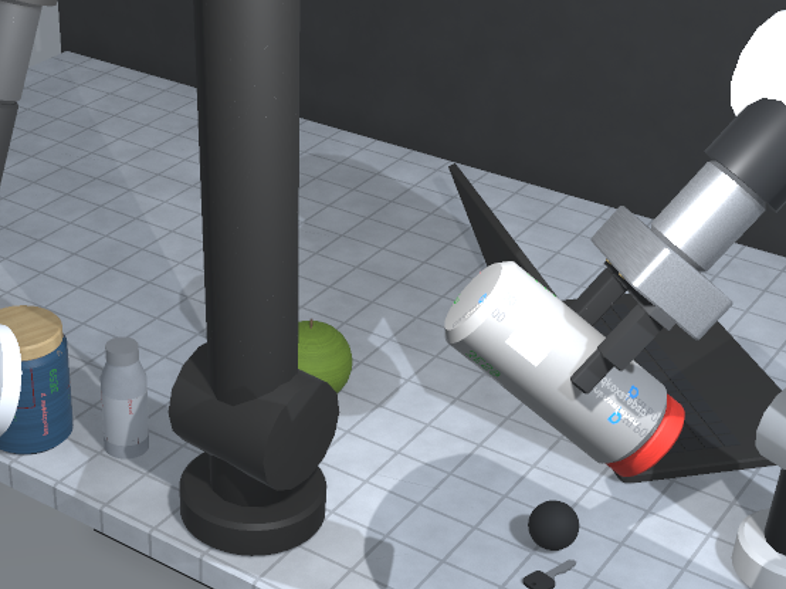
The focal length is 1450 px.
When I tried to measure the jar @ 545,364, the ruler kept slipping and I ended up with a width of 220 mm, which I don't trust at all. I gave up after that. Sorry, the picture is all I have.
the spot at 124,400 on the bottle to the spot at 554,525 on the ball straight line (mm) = 395
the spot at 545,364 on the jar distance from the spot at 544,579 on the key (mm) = 377
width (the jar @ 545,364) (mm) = 62
